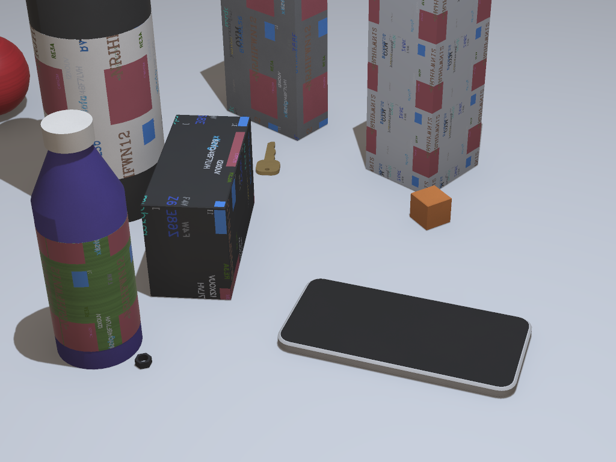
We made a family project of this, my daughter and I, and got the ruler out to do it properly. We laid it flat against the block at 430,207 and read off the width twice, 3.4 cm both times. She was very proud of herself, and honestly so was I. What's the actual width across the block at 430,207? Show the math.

True span = 3.4 cm (your figure)
Answer: 3.4 cm
